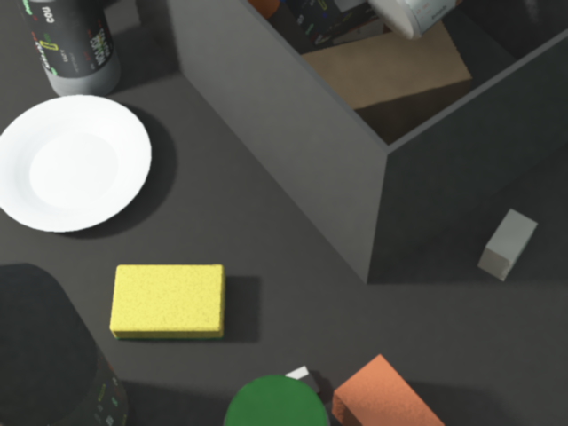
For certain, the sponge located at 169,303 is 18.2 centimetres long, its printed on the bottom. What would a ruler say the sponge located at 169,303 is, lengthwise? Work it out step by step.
Real size ≈ 18.2 cm (as stated)
No estimate is needed, so the answer is 18.2 cm.
